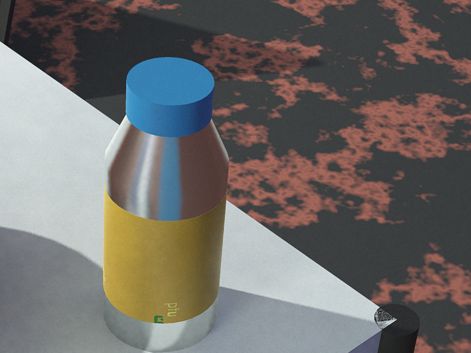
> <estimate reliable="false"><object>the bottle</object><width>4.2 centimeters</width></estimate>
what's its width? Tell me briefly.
My estimate is 4.3 centimeters.
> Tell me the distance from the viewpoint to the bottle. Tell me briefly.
I'd say 45.5 centimeters.
